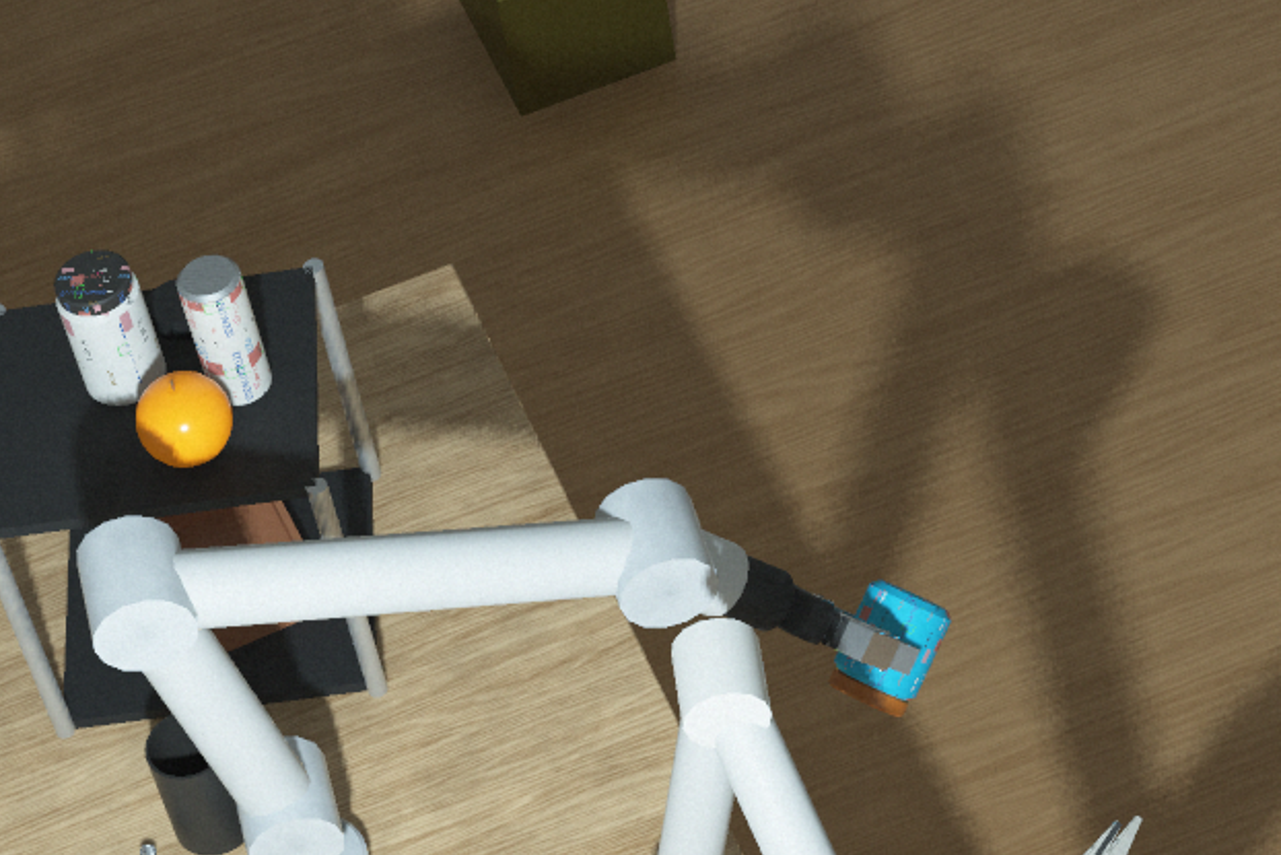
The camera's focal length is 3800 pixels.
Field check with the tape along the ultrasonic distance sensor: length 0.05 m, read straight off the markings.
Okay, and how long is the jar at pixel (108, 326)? 0.13 m.
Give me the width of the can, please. 0.05 m.
